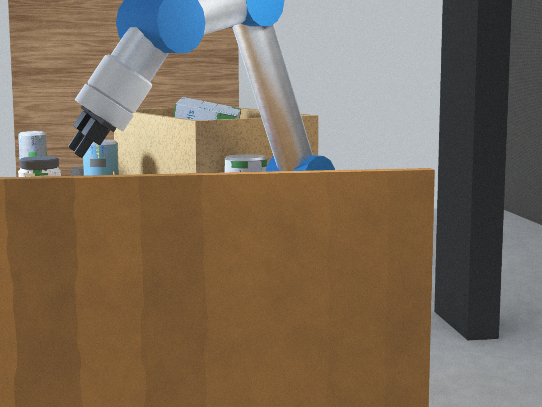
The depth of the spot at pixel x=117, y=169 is 1.8 metres.
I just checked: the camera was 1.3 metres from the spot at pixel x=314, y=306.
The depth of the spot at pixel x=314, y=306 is 1.3 metres.
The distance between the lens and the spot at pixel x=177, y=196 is 1.2 metres.
